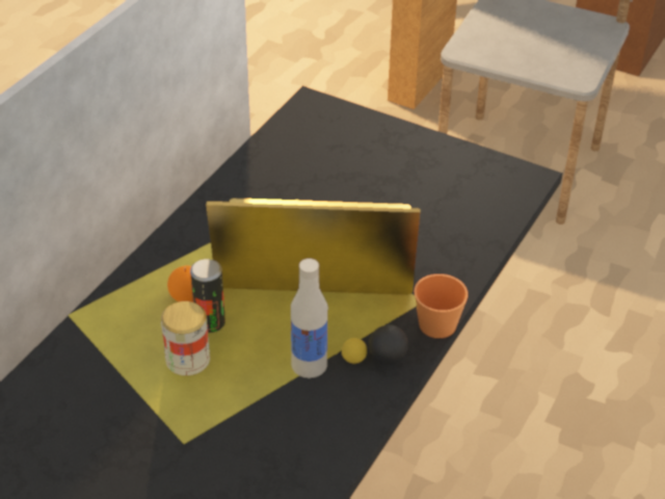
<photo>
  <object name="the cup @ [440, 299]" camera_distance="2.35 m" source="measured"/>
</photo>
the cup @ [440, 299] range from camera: 2.35 m.
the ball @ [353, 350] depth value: 2.23 m.
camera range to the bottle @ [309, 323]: 2.14 m.
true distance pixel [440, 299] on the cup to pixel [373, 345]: 0.2 m.
